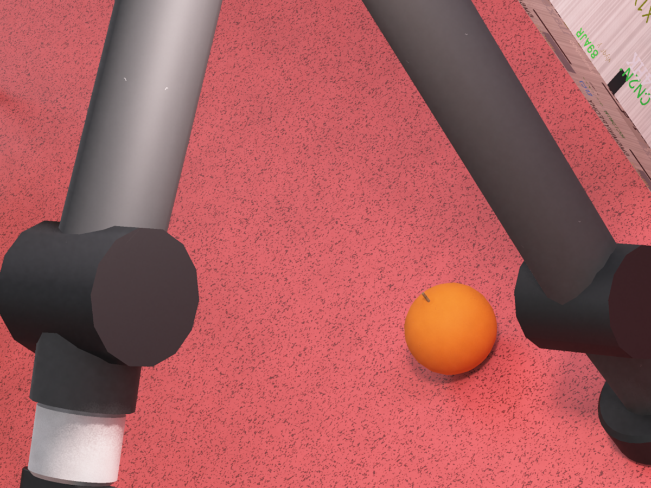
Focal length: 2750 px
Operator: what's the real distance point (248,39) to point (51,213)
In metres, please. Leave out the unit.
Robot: 0.27
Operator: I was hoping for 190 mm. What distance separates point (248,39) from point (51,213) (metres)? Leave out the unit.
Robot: 0.27
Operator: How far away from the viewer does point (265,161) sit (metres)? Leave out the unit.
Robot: 2.68
